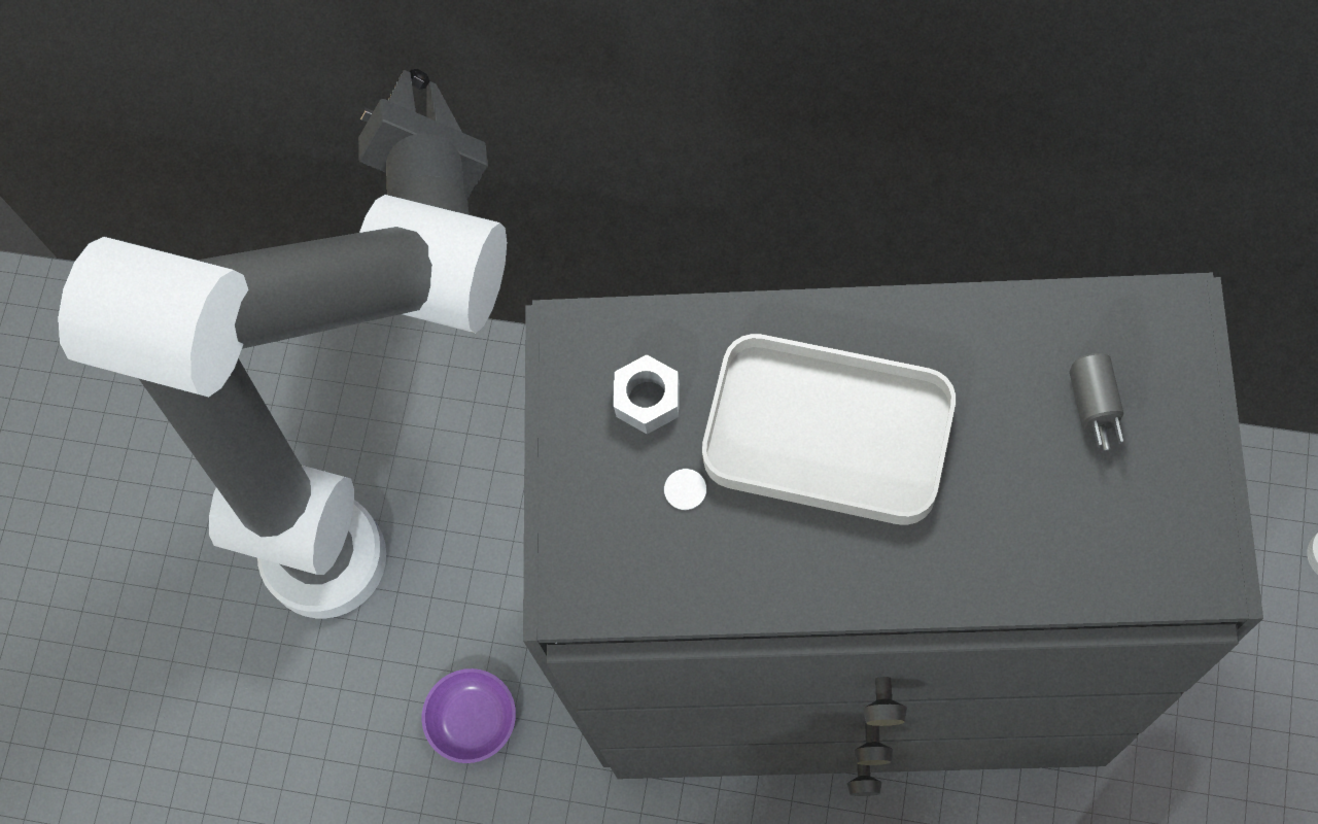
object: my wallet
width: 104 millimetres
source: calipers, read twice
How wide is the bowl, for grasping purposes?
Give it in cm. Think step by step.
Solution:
Depth ≈ 159.5 cm
Edge pixels: (422, 715), (515, 715)
Span in pixels = 515 − 422 = 93 px
Focal length ≈ 1860 px
Real span = depth × span in pixels / focal length = 159.5 × 93 / 1860 = 8.0 cm
